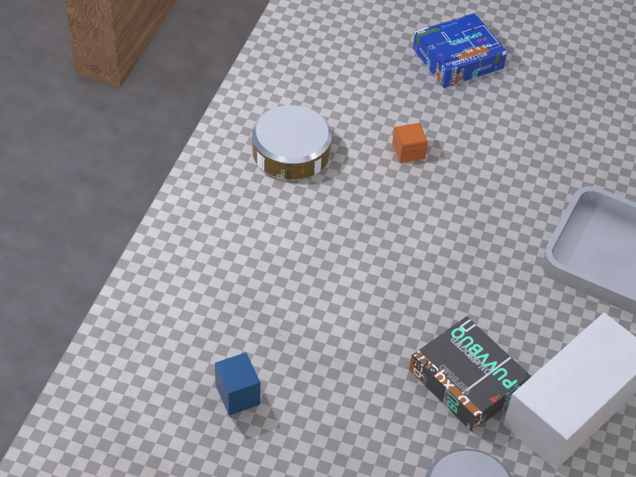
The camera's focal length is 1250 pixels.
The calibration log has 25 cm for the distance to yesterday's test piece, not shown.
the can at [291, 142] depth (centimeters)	131
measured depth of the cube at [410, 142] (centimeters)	133
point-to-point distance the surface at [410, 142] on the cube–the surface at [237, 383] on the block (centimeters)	36
